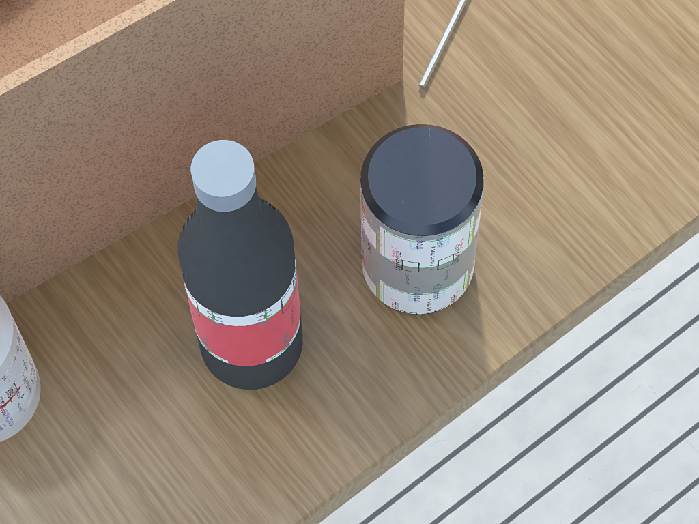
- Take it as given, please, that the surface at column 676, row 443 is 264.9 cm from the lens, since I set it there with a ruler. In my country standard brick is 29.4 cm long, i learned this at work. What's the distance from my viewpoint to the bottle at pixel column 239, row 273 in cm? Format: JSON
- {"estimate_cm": 135.6}
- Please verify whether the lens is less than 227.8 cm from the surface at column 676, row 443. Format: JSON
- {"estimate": false}
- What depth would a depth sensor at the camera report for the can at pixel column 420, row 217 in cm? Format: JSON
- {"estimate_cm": 142.3}
